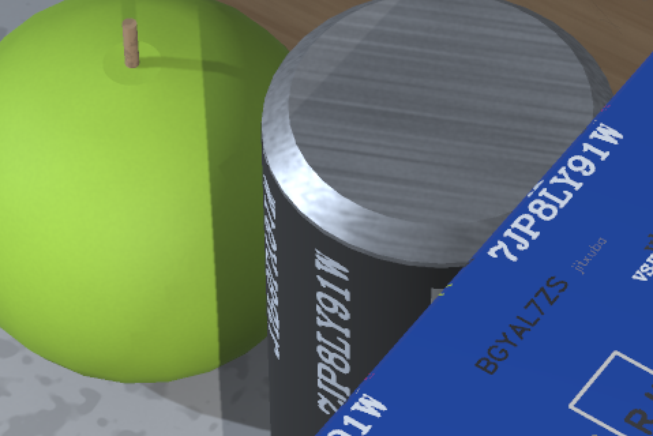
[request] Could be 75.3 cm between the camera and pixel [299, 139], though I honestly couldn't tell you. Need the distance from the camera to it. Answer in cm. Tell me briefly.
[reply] Pixel [299, 139] has a depth from the camera of 57.2 cm.
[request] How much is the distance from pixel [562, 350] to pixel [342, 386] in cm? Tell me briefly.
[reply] The distance from pixel [562, 350] to pixel [342, 386] is 10.9 cm.
